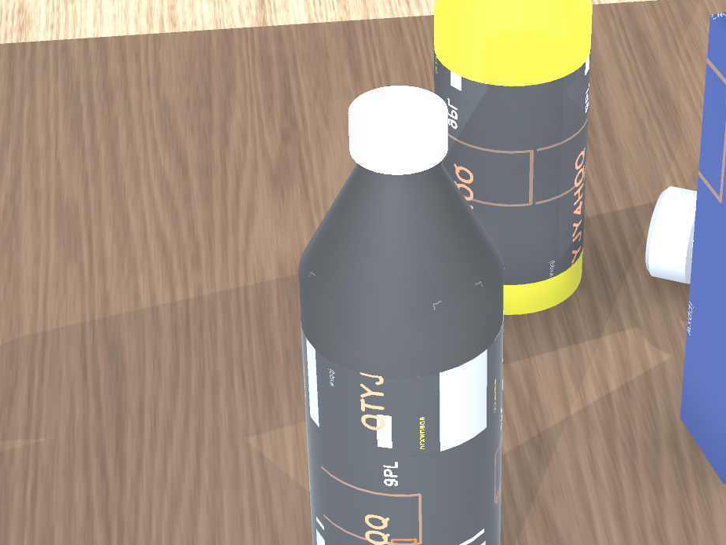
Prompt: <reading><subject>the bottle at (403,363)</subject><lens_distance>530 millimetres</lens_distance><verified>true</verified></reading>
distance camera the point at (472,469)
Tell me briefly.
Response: Along the camera's viewing axis, the point at (472,469) is 558 millimetres out.

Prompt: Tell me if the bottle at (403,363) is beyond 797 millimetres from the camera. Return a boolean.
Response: false

